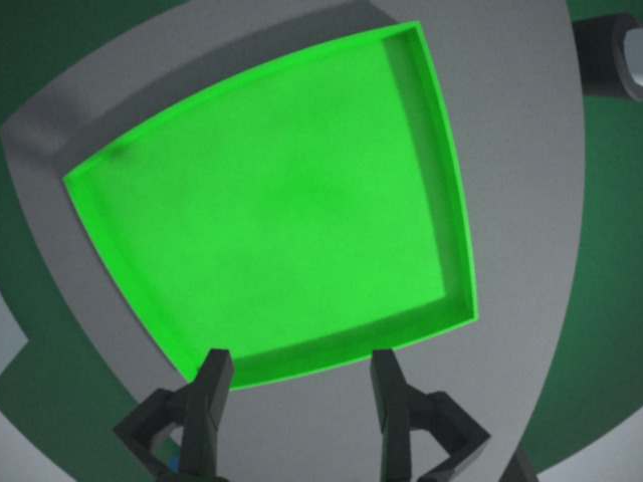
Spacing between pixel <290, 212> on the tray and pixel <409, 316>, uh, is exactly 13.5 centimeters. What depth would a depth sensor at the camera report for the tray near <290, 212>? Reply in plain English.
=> The camera is separated from the tray near <290, 212> by 21.3 centimeters.
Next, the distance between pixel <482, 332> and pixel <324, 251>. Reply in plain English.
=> Measured in 3D, the distance from pixel <482, 332> to pixel <324, 251> is 18.6 centimeters.
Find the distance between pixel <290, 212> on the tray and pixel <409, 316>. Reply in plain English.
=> The direct distance between pixel <290, 212> on the tray and pixel <409, 316> works out to 13.5 centimeters.
